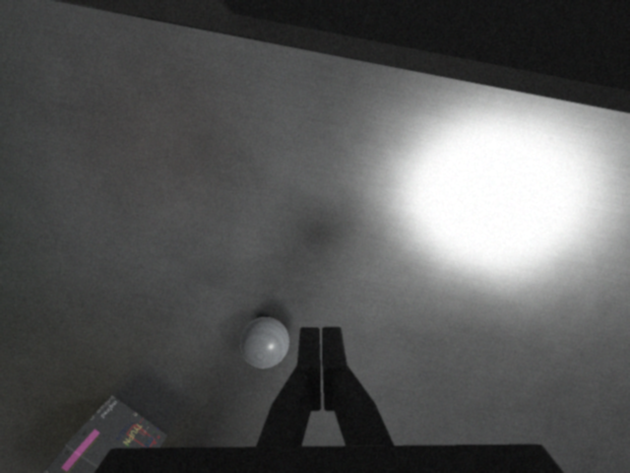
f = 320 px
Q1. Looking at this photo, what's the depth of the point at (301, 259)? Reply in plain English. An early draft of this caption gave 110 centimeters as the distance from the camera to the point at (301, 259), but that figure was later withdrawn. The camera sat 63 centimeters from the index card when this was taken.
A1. About 26.8 centimeters.

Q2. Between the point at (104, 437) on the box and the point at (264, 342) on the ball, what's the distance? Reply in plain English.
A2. Around 17.3 centimeters.

